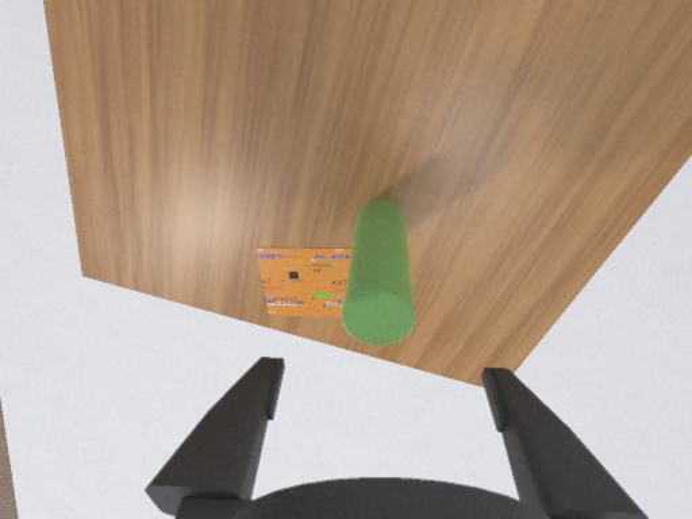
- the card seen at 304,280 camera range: 23cm
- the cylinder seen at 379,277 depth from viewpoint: 13cm
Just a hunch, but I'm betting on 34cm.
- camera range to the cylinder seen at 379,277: 13cm
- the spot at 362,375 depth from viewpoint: 28cm
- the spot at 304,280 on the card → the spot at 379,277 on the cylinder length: 11cm
